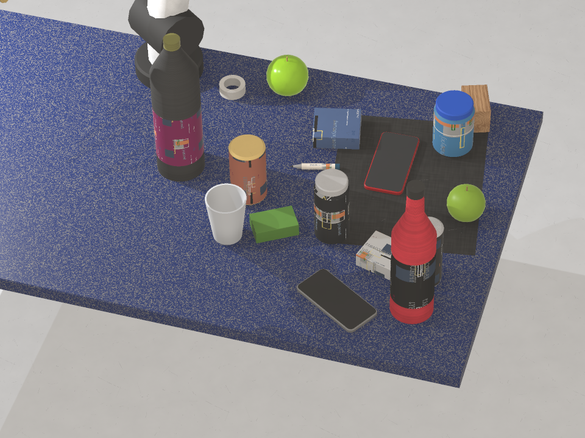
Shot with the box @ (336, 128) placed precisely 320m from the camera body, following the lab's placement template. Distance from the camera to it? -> That 320m doesn't fit this picture. I'd estimate 4.03m.
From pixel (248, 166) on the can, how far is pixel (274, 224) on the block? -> It's about 0.11m.
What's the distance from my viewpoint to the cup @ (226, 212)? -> 3.8m or so.
